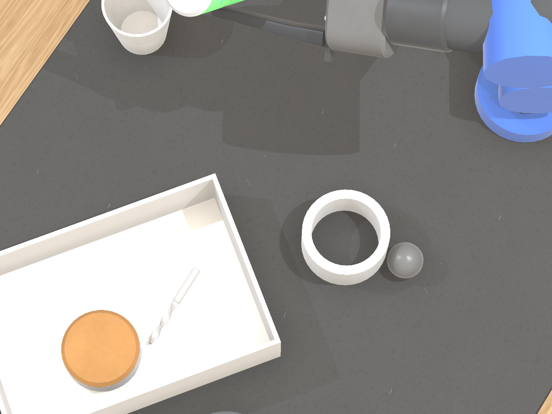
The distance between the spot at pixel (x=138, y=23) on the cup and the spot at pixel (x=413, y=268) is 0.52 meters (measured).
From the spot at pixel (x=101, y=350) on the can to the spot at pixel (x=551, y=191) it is 0.65 meters.
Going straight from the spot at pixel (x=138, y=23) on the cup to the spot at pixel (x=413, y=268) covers 0.52 meters.
